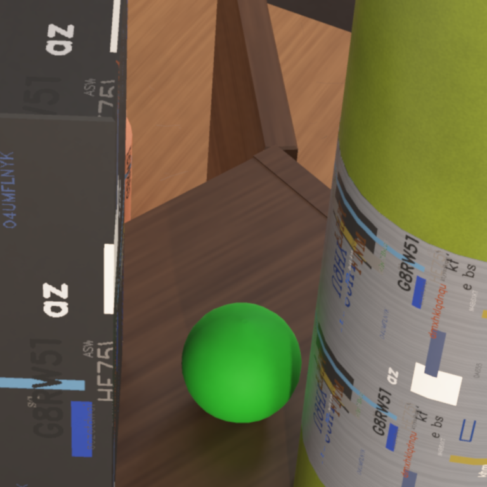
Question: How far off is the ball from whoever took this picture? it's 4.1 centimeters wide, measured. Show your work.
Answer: Physical size ≈ 4.1 cm (your figure)
Opposite edges: (187, 336), (294, 389)
Size in the image = sqrt((294 - 187)^2 + (389 - 336)^2) = 119 px
Focal length ≈ 1730 px
Depth = focal length * physical size / size in the image = 1730 * 4.1 / 119 = 59.6 cm
